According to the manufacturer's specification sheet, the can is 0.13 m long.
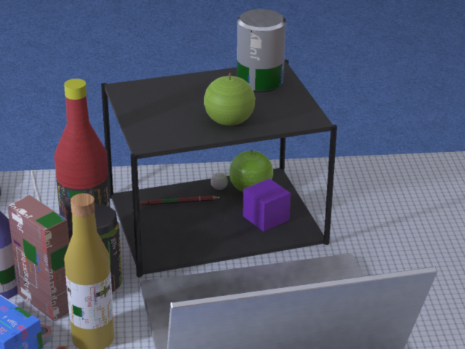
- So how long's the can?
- Using the given value, 0.13 m.
